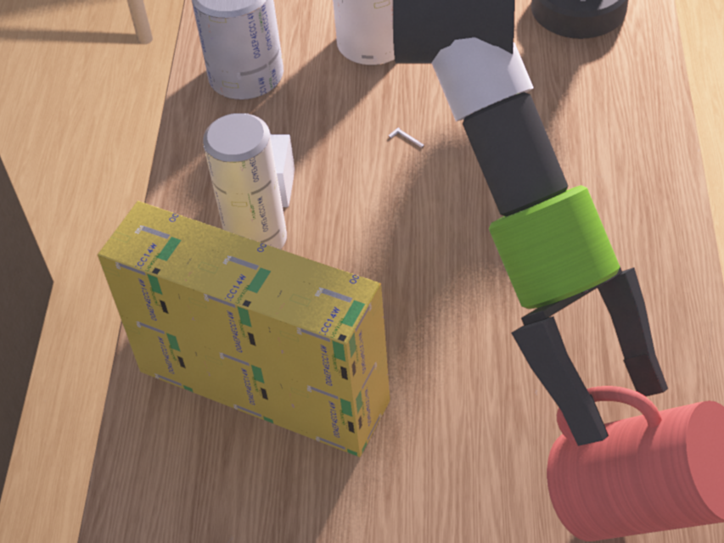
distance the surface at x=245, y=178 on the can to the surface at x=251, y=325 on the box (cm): 16.4
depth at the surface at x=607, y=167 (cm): 110.4
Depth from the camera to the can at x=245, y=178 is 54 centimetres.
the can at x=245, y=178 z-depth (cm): 54
